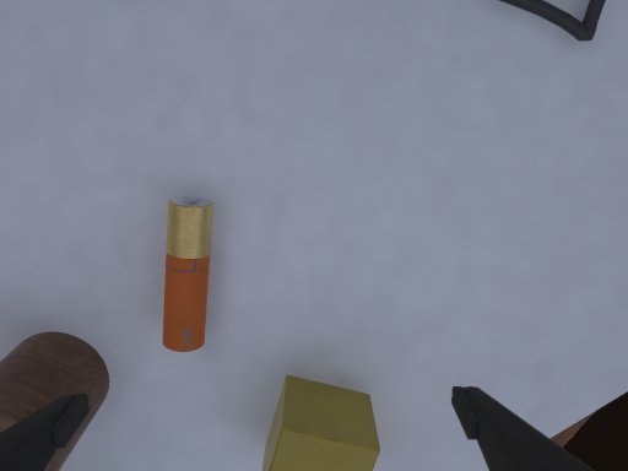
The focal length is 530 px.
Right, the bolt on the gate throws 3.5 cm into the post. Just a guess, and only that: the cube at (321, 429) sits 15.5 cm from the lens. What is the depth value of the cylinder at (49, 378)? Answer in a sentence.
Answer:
The z-distance from the camera to the cylinder at (49, 378) is 21.6 cm.
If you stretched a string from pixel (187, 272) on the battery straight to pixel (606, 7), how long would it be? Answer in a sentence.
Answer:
The 3D distance between pixel (187, 272) on the battery and pixel (606, 7) comes to 19.9 cm.
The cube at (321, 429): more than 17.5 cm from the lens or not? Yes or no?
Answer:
Yes
